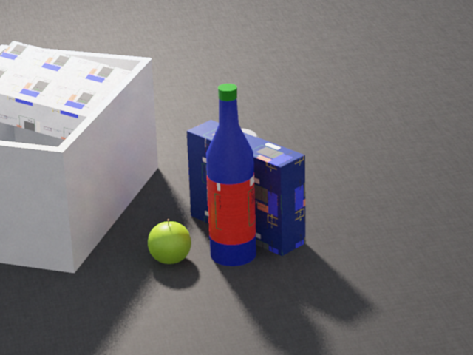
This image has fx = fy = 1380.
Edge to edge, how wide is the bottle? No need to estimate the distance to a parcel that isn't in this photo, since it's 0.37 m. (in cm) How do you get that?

Depth ≈ 221.0 cm
Edge pixels: (206, 175), (254, 173)
Apparent span = sqrt((254 - 206)^2 + (175 - 173)^2) = 48 px
Real span = depth * apparent span / focal length = 221.0 * 48 / 1380 = 7.7 cm
